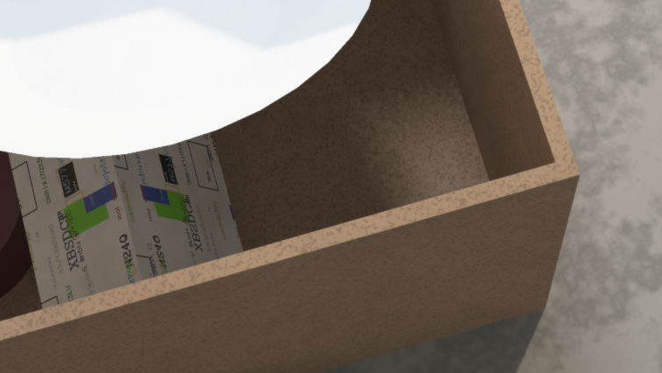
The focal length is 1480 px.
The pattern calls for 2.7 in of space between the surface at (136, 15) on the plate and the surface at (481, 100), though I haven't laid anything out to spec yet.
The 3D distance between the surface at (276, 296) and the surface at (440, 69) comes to 10 in.
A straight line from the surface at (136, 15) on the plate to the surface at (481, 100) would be 7.2 in long.
